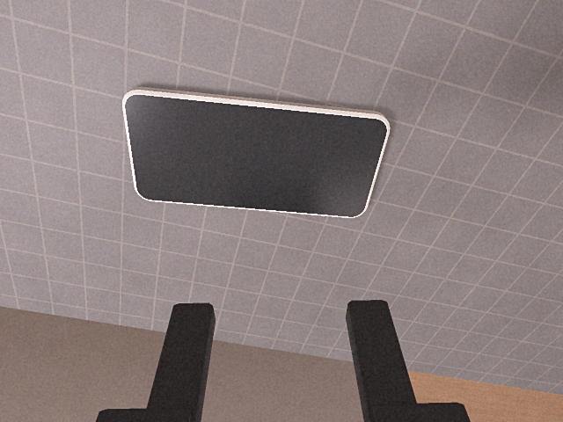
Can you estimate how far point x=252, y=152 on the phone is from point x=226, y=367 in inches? 21.6 in.
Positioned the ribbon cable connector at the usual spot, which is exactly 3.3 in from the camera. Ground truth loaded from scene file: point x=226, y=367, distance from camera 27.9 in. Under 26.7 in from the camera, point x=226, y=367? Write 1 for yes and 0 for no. 0
